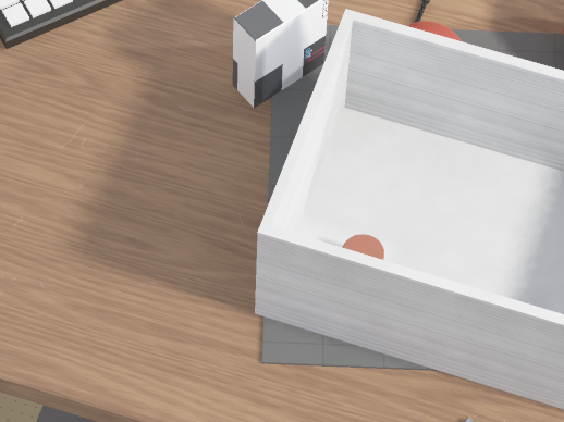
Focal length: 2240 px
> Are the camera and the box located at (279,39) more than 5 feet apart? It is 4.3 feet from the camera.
No.
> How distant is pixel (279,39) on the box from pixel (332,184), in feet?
0.3
